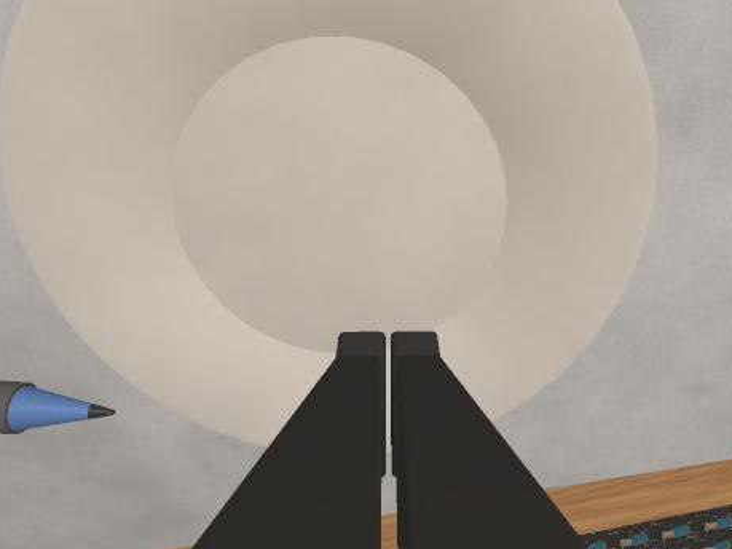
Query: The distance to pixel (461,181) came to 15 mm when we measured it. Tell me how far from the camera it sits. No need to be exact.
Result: That 15 mm doesn't fit this picture. I'd estimate 15 cm.
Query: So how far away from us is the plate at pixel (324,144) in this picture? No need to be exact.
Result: around 14 cm
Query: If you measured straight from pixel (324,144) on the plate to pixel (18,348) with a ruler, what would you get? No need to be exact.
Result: around 14 cm
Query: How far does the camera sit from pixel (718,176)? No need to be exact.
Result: around 15 cm
